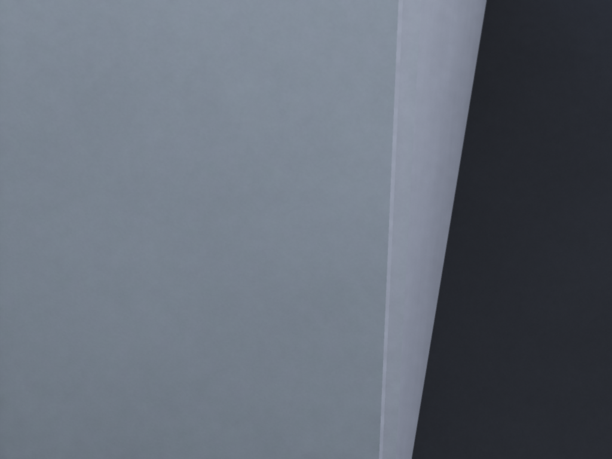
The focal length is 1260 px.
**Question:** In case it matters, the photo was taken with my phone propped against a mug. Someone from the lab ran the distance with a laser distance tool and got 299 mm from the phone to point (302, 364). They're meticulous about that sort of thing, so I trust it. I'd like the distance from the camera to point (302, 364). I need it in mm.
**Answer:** 299

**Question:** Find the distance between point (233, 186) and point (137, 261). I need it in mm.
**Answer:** 34

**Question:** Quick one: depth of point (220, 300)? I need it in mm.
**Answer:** 291

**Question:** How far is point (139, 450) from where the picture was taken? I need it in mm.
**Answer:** 329

